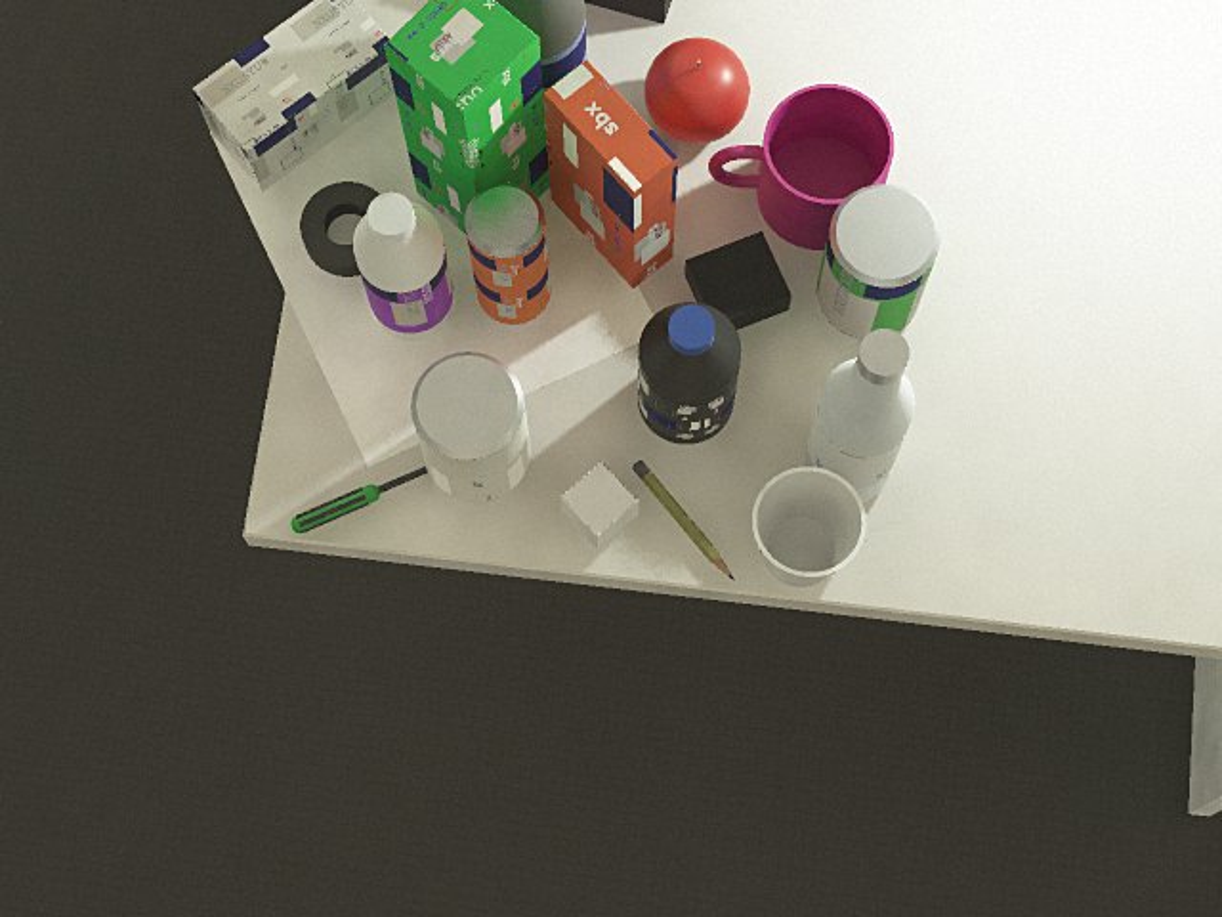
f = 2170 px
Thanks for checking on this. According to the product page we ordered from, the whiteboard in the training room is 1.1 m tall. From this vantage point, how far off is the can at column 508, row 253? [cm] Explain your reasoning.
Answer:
Actual size: about 5.1 cm
Edge pixels: (471, 257), (547, 250)
Size in pixels = sqrt((547 - 471)^2 + (257 - 250)^2) = 76 px
Distance from the camera = focal length * actual size / size in pixels = 2170 * 5.1 / 76 = 145.6 cm
